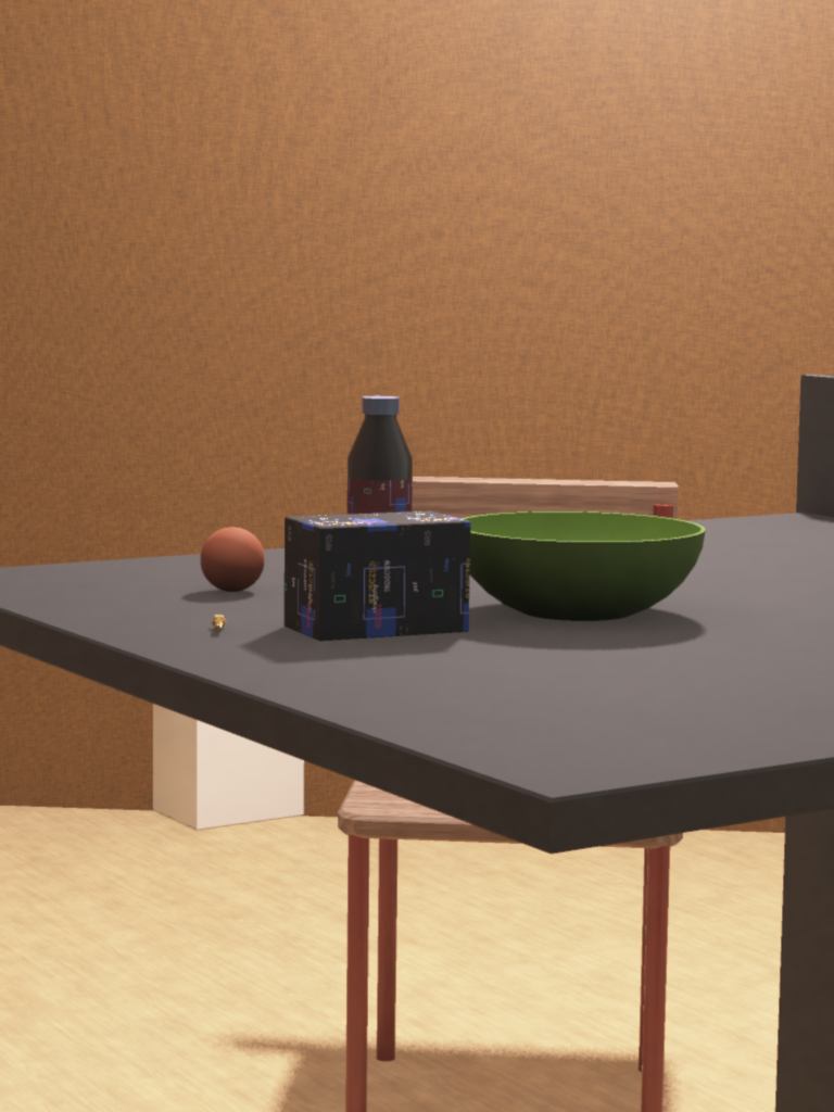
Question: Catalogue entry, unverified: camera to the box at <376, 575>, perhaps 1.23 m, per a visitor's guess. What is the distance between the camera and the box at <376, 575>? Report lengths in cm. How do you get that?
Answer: Real span ≈ 13.5 cm
Edge pixels: (285, 579), (469, 572)
Span in the image = sqrt((469 - 285)^2 + (579 - 572)^2) = 184 px
Focal length ≈ 2340 px
Depth = focal length * real span / span in the image = 2340 * 13.5 / 184 = 171.7 cm
